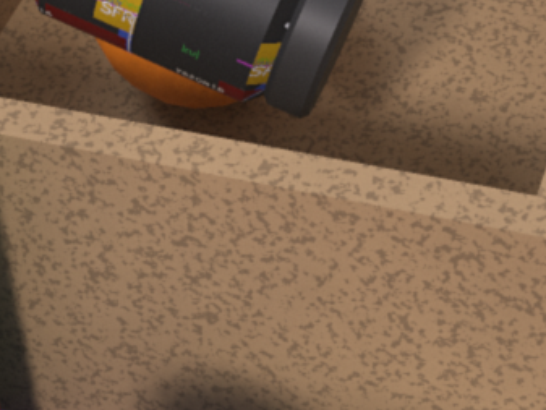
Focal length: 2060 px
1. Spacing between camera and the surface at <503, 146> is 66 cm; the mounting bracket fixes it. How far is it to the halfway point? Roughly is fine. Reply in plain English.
Going by the figure you gave, it's 33 cm.
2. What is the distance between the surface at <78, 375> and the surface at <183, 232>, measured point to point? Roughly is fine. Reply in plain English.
It comes to 8 cm.
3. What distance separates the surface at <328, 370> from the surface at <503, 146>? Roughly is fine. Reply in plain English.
15 cm
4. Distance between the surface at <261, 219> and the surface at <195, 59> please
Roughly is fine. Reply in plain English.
Straight line: 9 cm.
